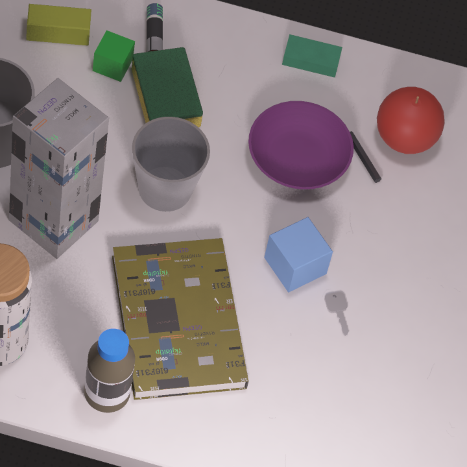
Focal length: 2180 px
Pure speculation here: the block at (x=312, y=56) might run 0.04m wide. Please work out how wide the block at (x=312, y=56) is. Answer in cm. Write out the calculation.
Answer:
Distance ≈ 244.5 cm
Edges: (308, 71), (315, 41)
Span in pixels = √((315 − 308)² + (71 − 41)²) = 31 px
Actual span = distance × span in pixels / focal length = 244.5 × 31 / 2180 = 3.5 cm
